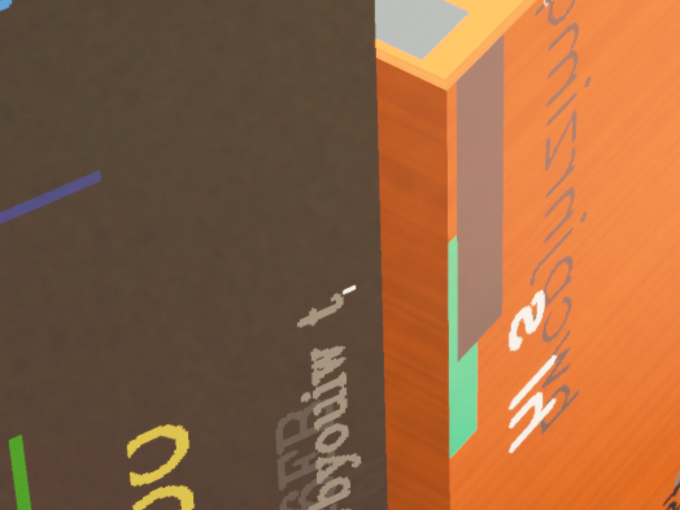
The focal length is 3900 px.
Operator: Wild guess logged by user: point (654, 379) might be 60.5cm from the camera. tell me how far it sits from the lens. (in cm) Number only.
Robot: 56.2
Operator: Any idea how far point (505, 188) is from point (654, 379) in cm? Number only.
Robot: 8.1
